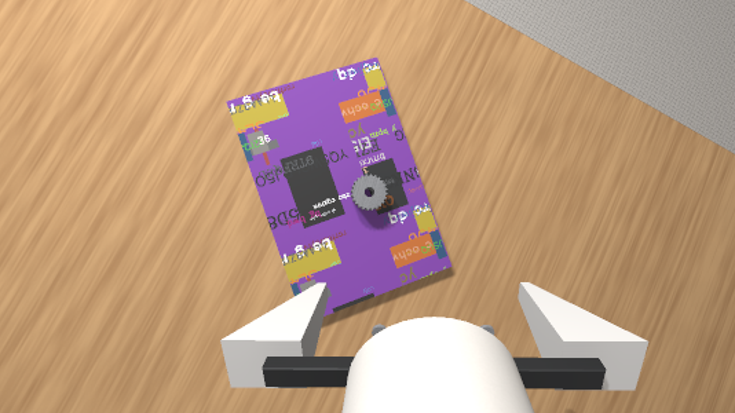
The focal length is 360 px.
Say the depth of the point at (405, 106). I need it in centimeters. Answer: Around 30 centimeters.
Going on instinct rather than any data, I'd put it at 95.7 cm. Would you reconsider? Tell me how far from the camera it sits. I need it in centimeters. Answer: Around 30 centimeters.
